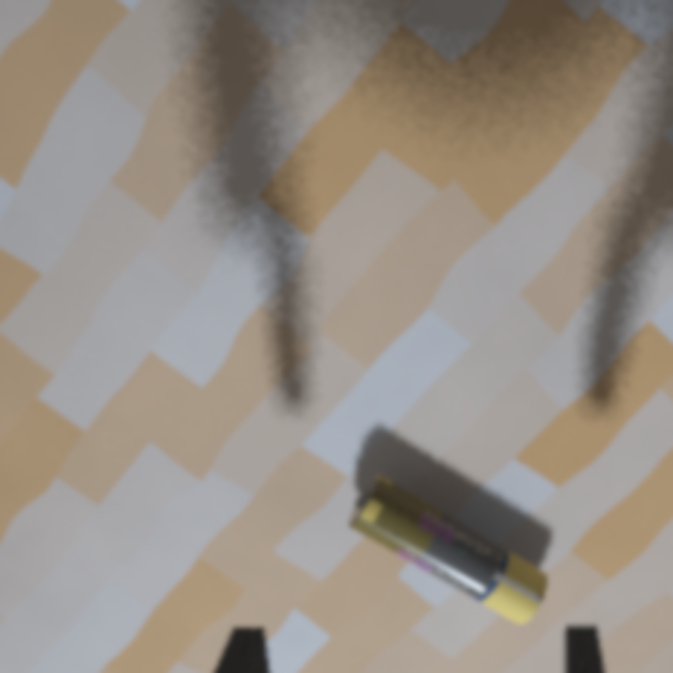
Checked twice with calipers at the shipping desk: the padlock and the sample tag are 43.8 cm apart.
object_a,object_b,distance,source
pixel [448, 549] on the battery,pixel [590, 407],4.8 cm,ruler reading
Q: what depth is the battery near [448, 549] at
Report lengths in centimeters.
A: Relative to the camera, the battery near [448, 549] sits at a depth of 20.5 cm.
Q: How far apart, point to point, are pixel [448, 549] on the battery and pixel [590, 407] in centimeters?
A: As the crow flies, pixel [448, 549] on the battery to pixel [590, 407] is 4.8 cm.
